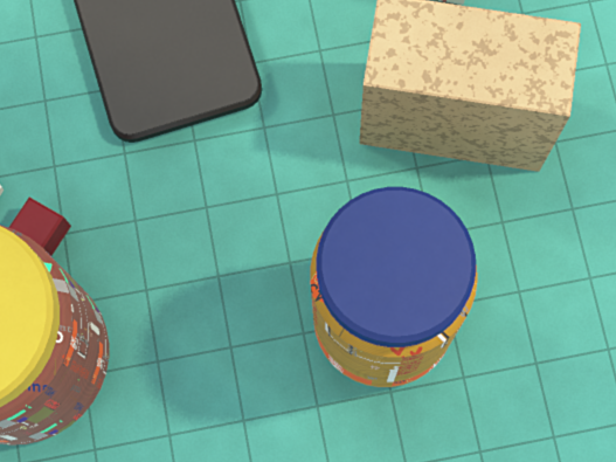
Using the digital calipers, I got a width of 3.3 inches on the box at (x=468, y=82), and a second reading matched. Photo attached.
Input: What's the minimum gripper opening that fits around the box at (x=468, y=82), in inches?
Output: 3.3 inches
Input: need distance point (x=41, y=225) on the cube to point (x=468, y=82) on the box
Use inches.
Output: I get 7.8 inches.
